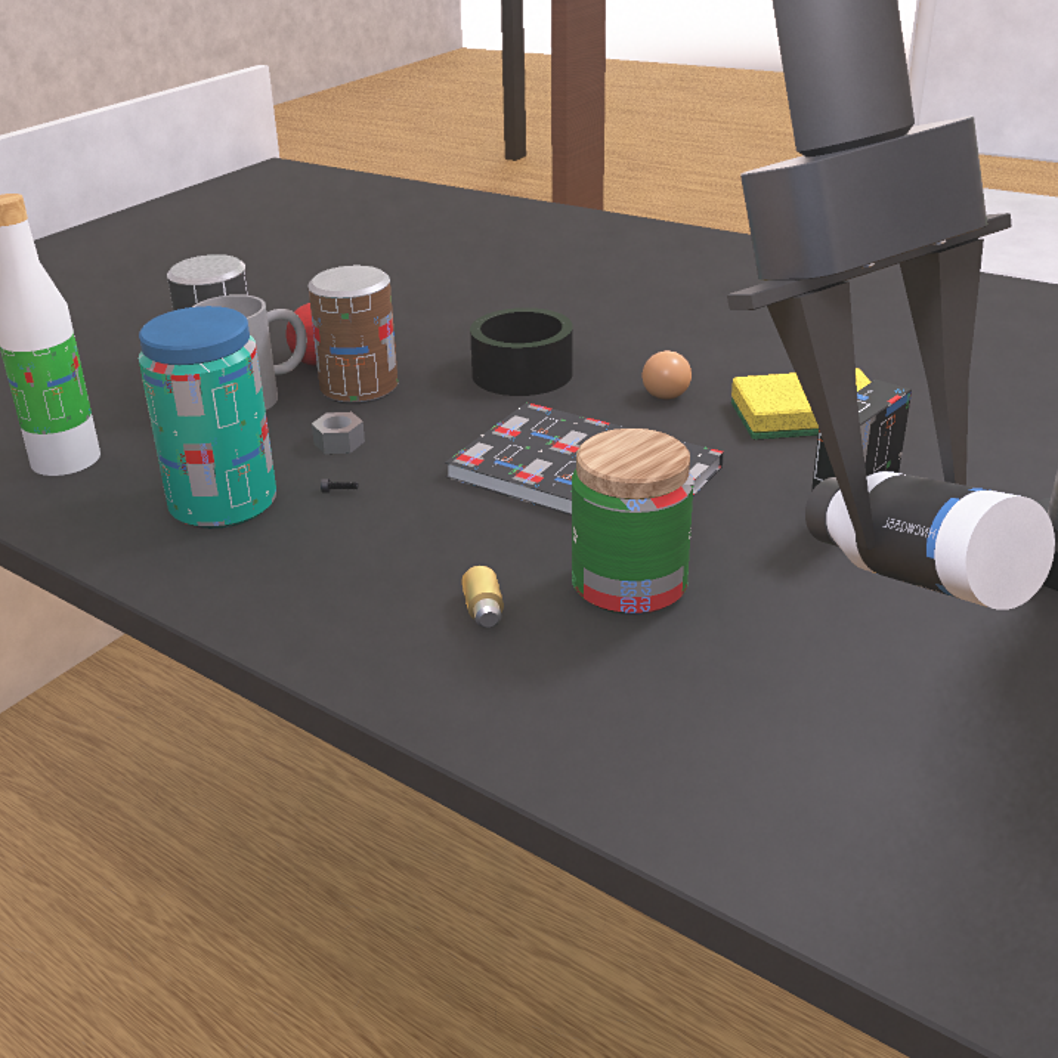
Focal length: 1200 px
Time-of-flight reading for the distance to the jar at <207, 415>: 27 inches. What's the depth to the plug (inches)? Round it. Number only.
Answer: 24
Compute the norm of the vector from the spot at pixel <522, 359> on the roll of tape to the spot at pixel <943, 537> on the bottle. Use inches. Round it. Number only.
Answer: 20
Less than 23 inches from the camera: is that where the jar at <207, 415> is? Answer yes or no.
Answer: no
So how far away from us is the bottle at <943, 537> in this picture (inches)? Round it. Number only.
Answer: 14
